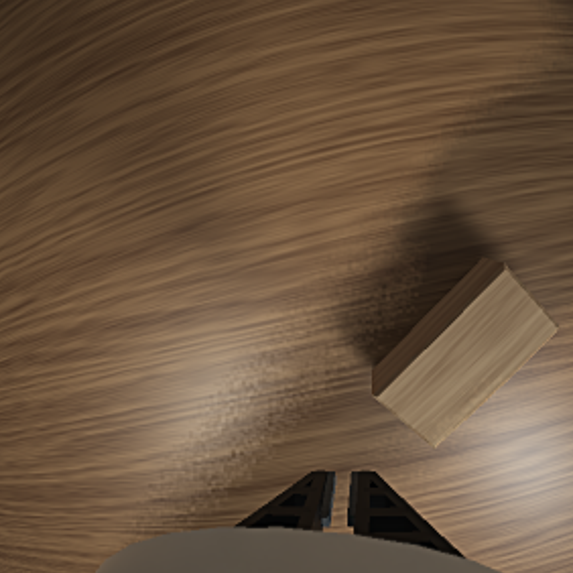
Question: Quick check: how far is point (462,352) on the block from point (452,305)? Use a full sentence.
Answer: Between point (462,352) on the block and point (452,305), the distance is 1.9 centimetres.

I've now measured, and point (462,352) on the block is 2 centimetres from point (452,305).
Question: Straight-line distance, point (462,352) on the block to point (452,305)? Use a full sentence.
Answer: Between point (462,352) on the block and point (452,305), the distance is 2 centimetres.

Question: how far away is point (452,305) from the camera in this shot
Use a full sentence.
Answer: The range from the camera to point (452,305) is 15.6 centimetres.

